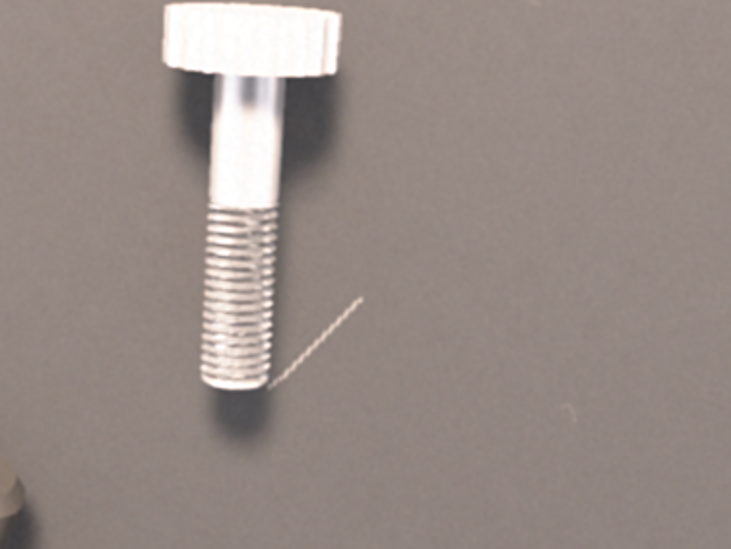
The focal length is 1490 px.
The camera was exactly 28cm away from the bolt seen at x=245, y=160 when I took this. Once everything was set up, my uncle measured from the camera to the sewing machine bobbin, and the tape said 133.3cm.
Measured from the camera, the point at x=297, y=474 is 32cm away.
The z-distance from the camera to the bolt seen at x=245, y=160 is 28cm.
